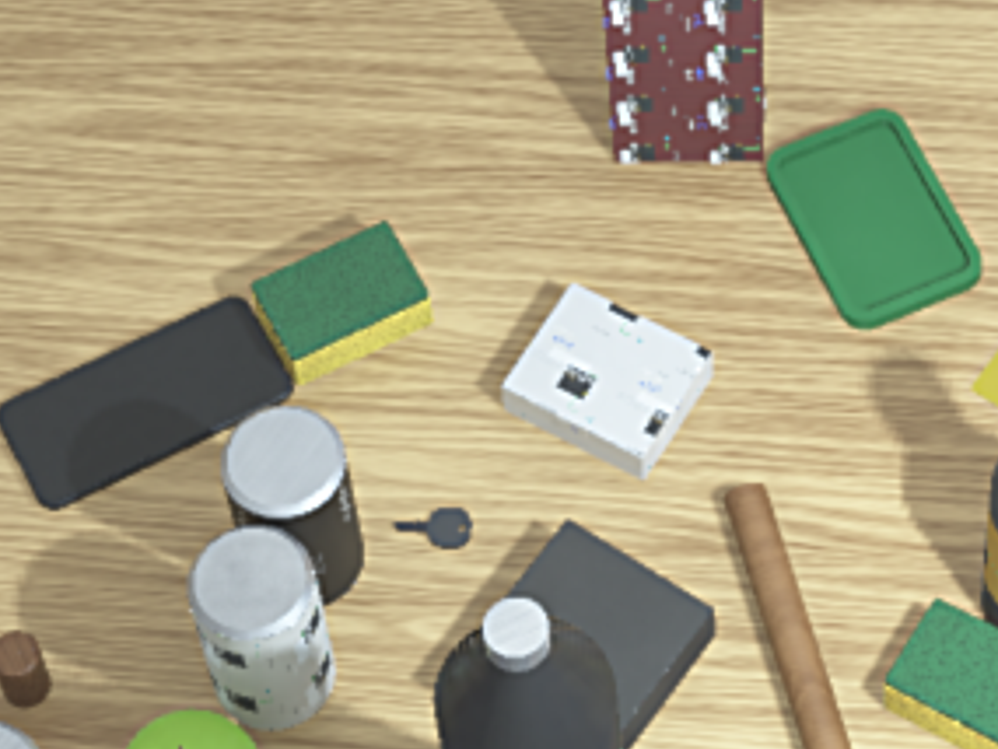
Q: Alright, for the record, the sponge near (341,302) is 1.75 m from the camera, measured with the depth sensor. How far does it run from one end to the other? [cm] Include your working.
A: Depth = 175.0 cm (from the question)
Edges: (272, 335), (414, 268)
Span in the image = sqrt((414 - 272)^2 + (335 - 268)^2) = 157 px
Focal length: about 4120 px
Physical span = depth * span in the image / focal length = 175.0 * 157 / 4120 = 6.7 cm
